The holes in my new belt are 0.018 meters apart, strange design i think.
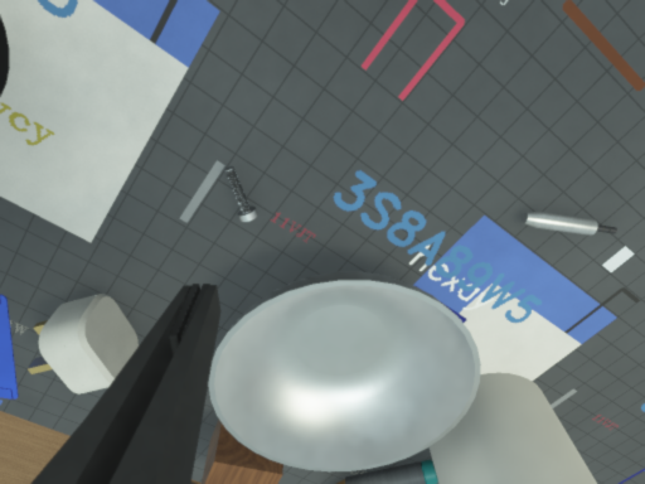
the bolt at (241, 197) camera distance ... 0.207 meters.
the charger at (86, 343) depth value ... 0.21 meters.
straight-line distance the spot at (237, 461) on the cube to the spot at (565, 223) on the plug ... 0.228 meters.
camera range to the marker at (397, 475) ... 0.32 meters.
